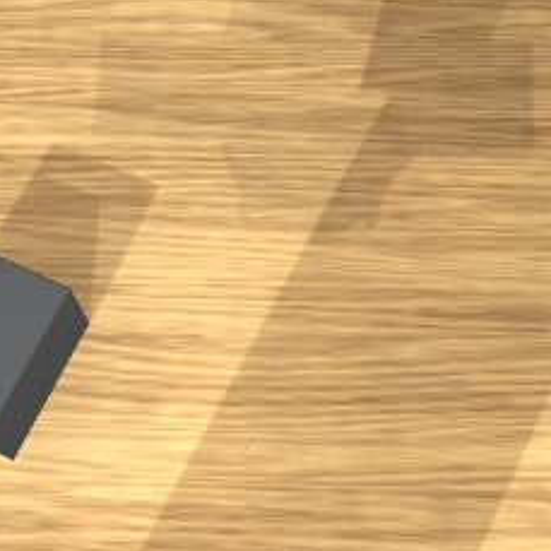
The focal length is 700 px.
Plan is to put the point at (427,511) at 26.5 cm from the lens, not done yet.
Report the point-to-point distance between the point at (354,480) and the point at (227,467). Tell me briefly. Between the point at (354,480) and the point at (227,467), the distance is 3.8 cm.
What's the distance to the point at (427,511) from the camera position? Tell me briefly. The distance between the lens and the point at (427,511) is 21 cm.
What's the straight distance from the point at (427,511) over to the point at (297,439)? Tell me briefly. Going straight from the point at (427,511) to the point at (297,439) covers 4.3 cm.
